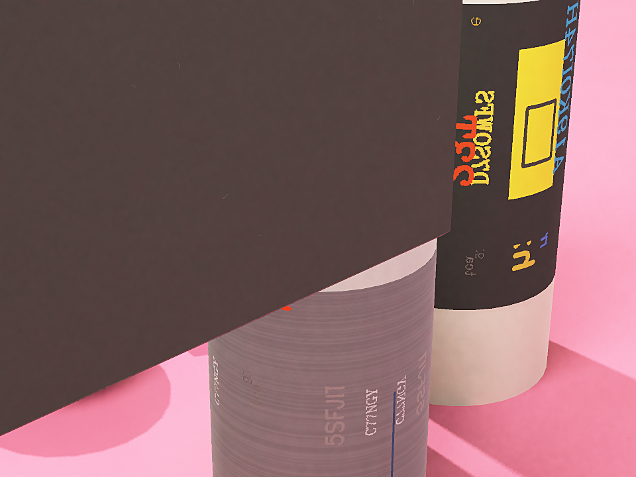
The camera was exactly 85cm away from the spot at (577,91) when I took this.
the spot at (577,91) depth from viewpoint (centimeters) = 85
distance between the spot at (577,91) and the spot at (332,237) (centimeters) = 61
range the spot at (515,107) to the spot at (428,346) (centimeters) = 13
